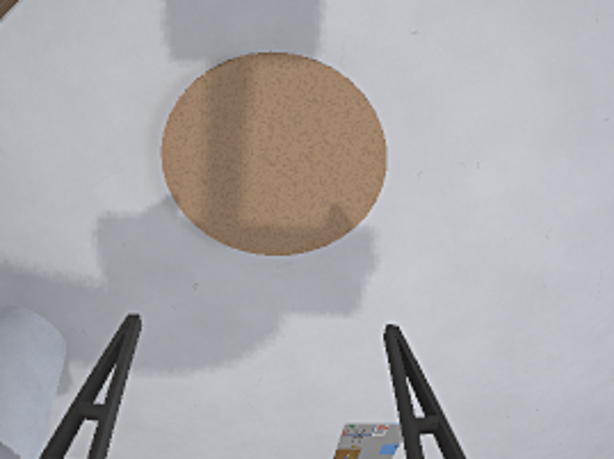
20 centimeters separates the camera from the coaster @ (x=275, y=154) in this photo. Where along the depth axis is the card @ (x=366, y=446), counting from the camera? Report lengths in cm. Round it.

37

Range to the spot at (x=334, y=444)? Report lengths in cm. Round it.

36

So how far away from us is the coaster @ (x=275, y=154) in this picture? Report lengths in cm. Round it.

20

